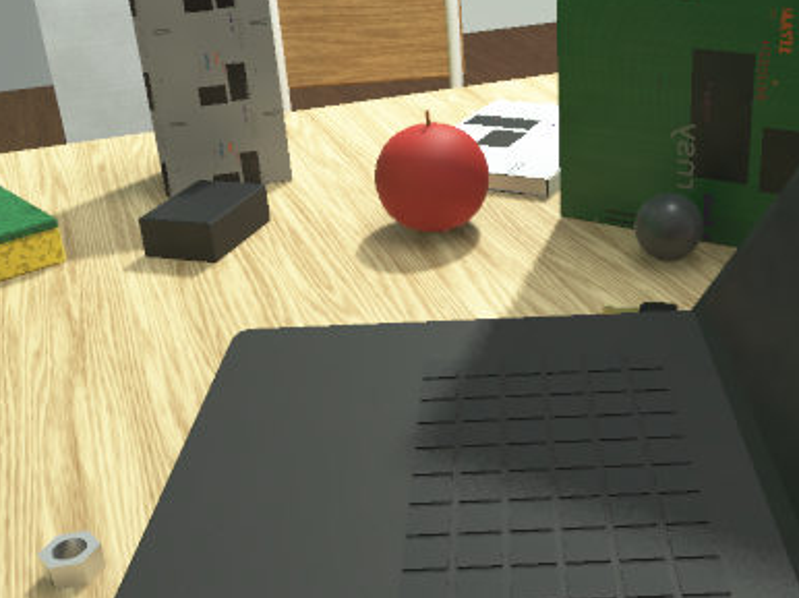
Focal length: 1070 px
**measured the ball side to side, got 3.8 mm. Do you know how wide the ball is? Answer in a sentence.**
About 3.8 cm, going by the photo. Is 3.8 mm a typo?

